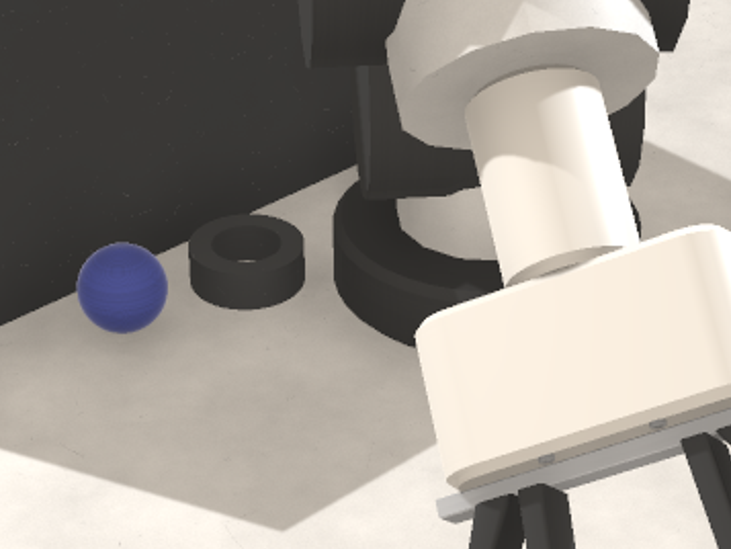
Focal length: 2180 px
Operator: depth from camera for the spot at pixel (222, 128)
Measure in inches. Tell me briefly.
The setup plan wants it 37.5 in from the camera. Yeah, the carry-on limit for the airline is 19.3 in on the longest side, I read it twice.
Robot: Around 40.1 in.
